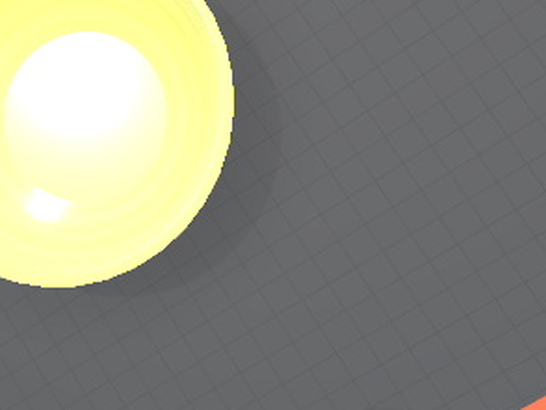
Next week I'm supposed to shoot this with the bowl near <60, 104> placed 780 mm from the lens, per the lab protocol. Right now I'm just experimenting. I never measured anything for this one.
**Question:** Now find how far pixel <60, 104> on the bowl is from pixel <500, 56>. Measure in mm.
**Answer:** 152 mm

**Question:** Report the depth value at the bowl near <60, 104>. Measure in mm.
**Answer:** 249 mm

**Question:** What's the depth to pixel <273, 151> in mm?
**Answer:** 250 mm

